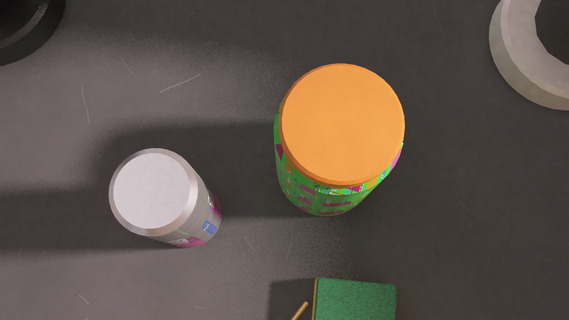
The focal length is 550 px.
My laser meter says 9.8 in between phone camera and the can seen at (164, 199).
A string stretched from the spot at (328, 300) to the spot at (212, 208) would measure 3.3 in.
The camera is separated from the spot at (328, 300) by 12.3 in.
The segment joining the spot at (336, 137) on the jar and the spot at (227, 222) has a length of 5.1 in.
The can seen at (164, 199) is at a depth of 9.8 in.
